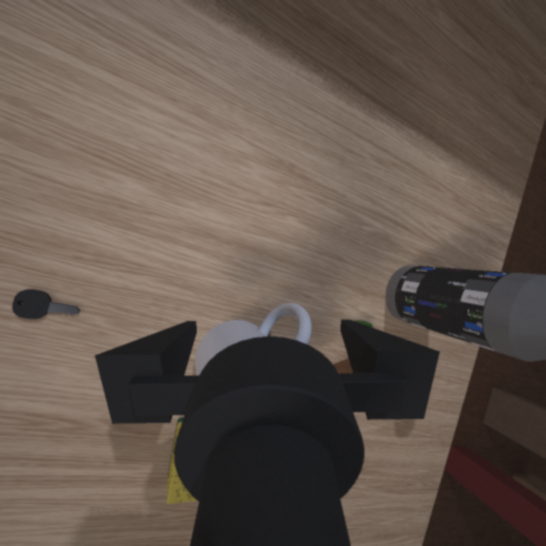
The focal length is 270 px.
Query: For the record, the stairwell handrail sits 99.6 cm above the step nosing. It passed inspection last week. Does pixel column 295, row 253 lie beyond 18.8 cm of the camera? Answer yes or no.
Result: yes
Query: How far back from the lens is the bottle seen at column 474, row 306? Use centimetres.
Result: 22.6 cm
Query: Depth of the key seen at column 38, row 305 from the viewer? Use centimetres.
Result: 20.5 cm
